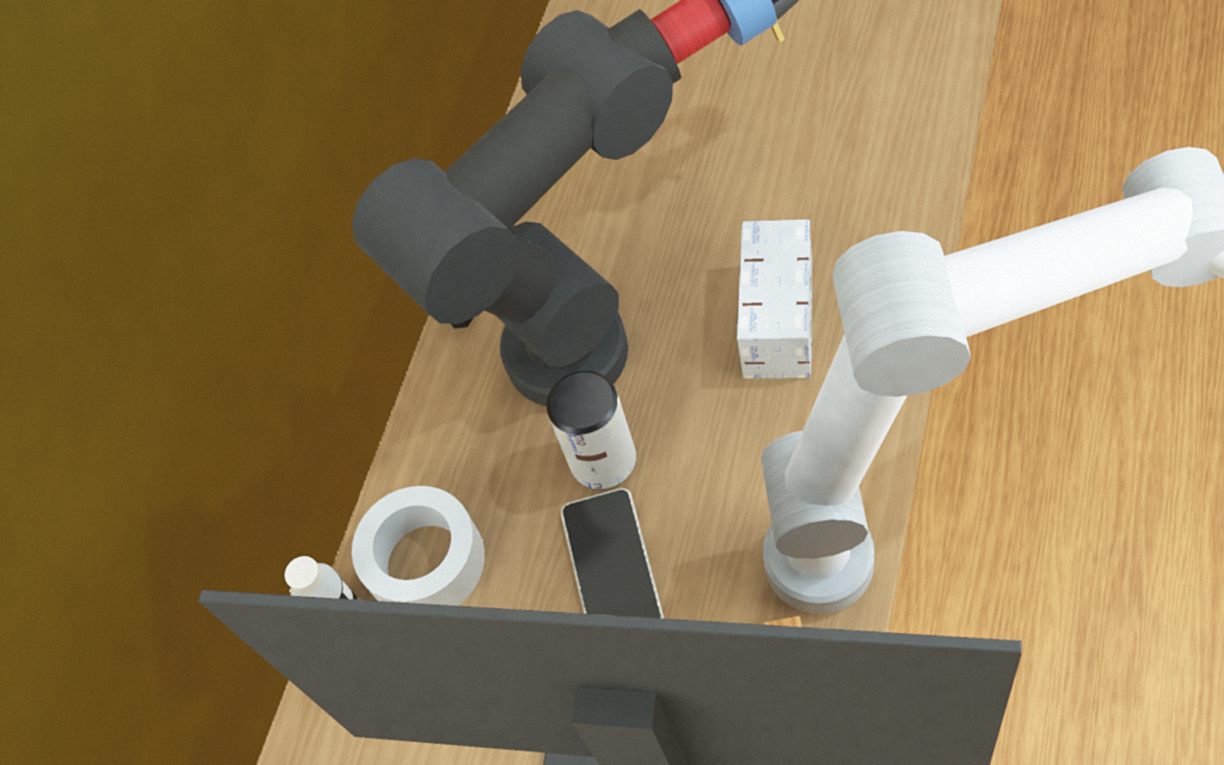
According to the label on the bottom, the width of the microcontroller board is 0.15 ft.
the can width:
0.2 ft
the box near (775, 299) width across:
0.2 ft
